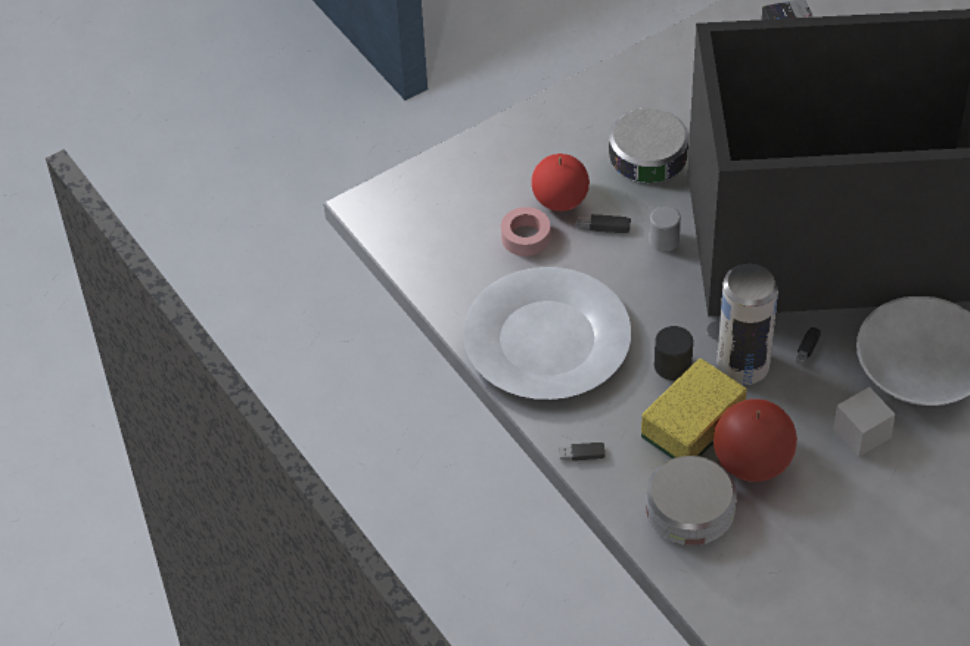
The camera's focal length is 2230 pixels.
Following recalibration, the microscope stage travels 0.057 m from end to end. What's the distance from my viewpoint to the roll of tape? 2.34 m
